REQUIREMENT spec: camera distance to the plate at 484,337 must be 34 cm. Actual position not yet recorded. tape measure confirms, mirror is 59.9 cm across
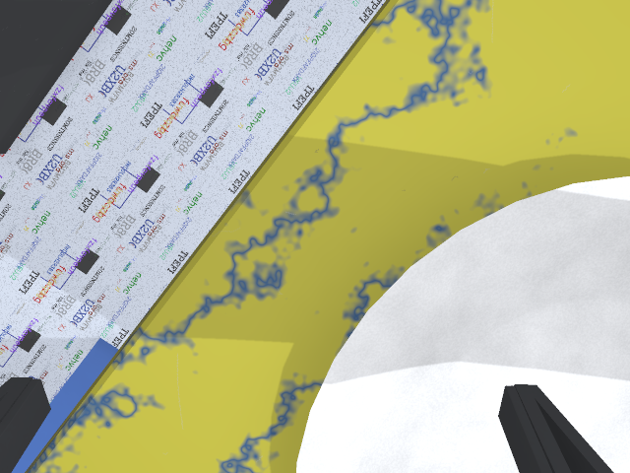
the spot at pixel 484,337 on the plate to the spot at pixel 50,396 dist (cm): 108.8
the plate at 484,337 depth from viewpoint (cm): 18.8
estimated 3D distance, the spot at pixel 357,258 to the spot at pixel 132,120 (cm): 87.3
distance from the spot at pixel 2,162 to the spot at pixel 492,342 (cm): 100.4
